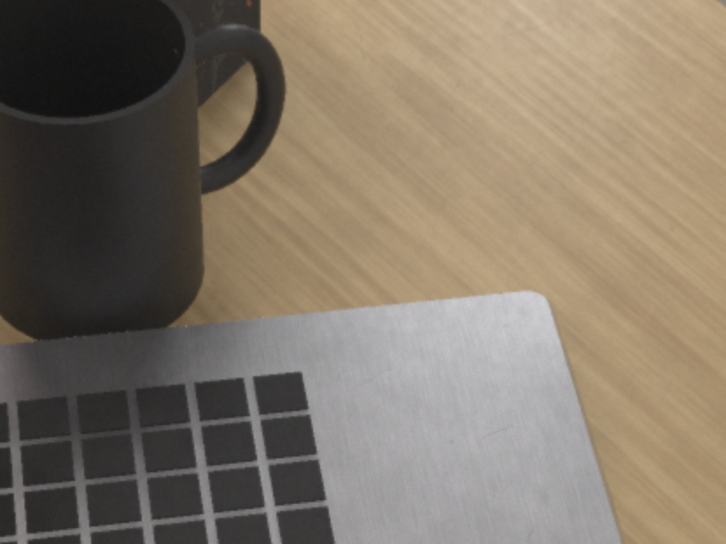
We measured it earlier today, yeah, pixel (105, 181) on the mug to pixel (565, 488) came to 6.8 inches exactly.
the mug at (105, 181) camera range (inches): 28.7
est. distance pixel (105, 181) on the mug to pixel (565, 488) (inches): 6.8
